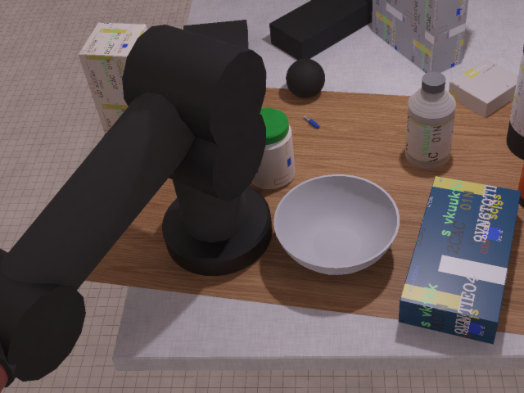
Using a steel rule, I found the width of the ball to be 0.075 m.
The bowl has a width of 0.195 m.
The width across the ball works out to 0.075 m.
